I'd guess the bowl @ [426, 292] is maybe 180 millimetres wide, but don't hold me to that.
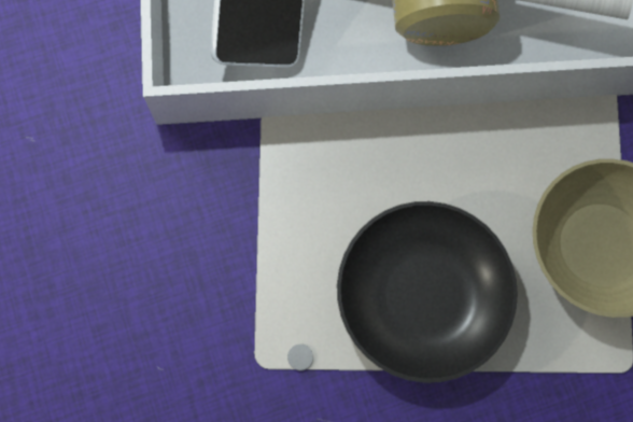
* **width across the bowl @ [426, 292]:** 132 millimetres
